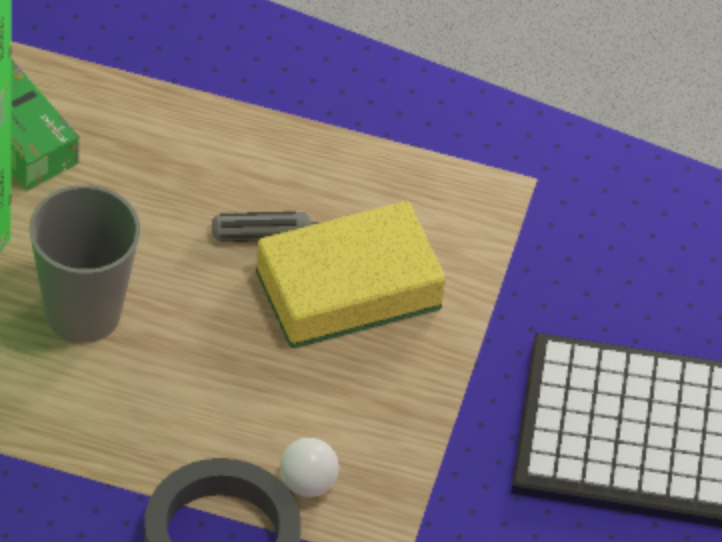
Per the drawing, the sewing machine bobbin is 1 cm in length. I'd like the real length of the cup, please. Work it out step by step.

Distance ≈ 300.8 cm
Endpoints: (85, 185), (85, 343)
Size in the image = 343 - 185 = 158 px
Focal length ≈ 4360 px
Actual size = distance · size in the image / focal length = 300.8 · 158 / 4360 = 10.9 cm
